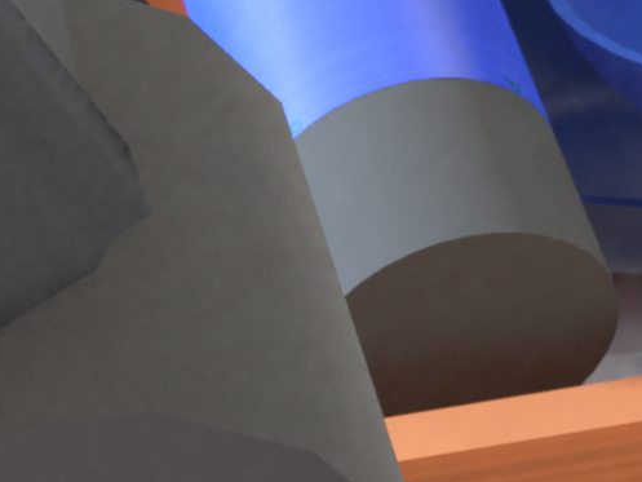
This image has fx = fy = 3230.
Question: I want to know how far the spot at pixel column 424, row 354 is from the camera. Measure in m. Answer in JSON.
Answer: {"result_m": 0.597}

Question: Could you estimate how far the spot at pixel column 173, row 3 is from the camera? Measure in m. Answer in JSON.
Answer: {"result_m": 0.835}

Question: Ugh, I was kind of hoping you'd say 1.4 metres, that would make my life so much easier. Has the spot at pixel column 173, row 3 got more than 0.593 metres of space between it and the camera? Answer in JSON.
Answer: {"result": true}

